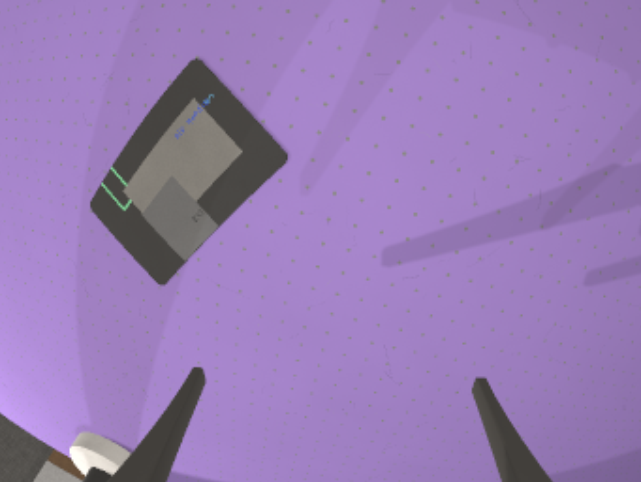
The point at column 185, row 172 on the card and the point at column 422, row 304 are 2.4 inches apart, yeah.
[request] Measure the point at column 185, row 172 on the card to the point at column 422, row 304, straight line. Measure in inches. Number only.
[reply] 2.4
